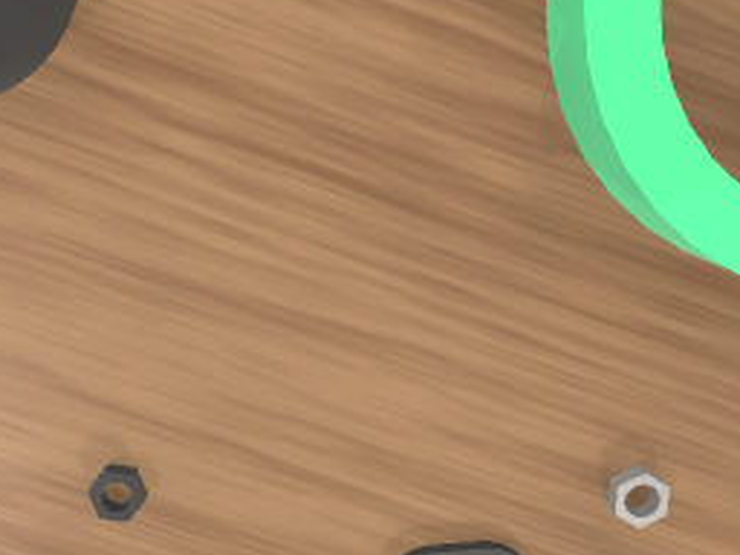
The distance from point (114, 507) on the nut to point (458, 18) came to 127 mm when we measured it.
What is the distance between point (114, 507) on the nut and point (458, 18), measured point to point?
127 mm.

